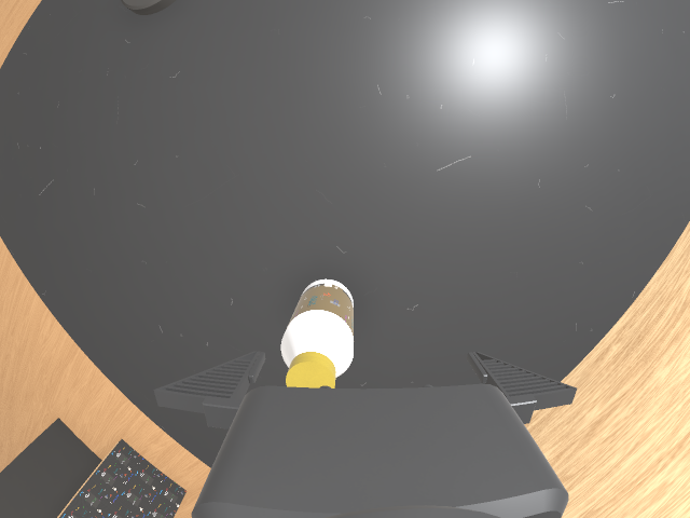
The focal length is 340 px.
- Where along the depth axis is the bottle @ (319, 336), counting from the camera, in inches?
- ~8.6 inches
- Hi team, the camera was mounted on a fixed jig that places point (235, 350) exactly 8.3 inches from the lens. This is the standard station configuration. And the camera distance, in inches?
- 8.3 inches
